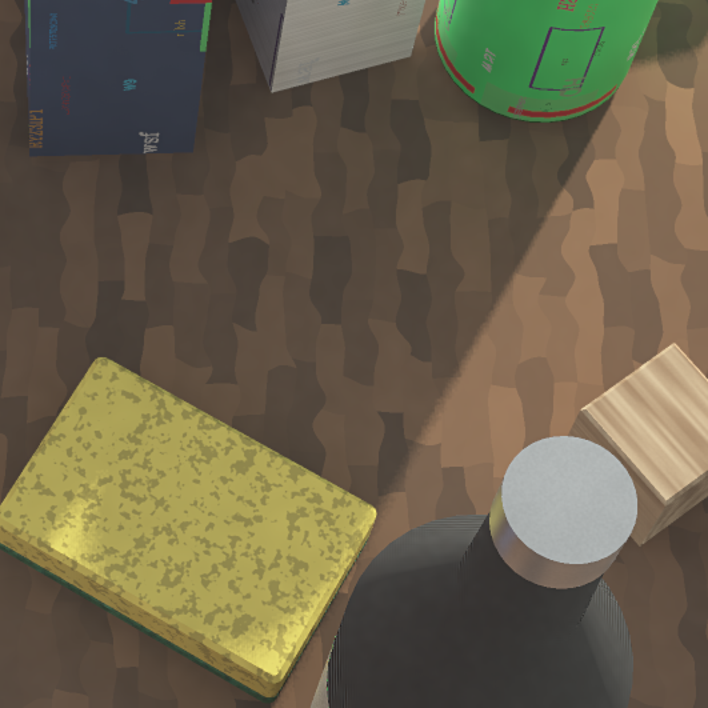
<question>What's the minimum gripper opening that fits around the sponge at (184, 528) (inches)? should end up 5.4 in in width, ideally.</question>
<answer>Probably around 2.9 in.</answer>
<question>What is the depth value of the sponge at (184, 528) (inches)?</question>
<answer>33.9 in or so.</answer>
